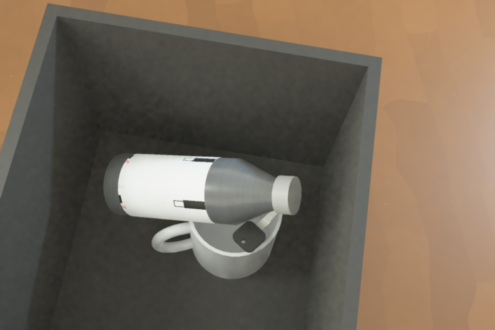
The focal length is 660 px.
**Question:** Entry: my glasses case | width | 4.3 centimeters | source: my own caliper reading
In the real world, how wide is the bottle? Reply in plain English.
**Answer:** Around 5.2 centimeters across.

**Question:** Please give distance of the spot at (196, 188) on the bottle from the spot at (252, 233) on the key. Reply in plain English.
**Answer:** Around 7.6 centimeters.

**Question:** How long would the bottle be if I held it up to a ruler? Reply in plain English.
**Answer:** Around 16.6 centimeters, longest side.

